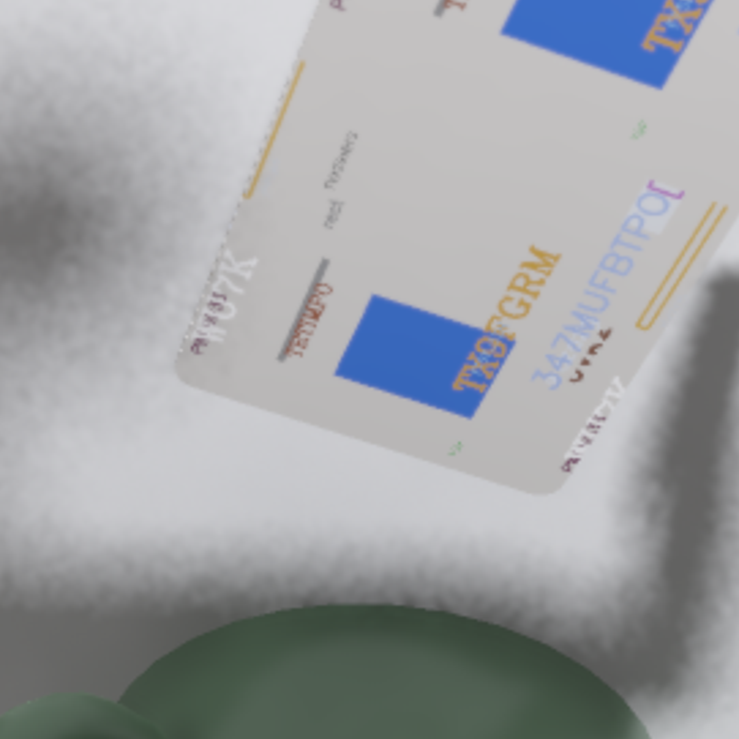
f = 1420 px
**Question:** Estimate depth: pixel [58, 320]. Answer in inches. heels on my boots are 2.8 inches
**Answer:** 7.1

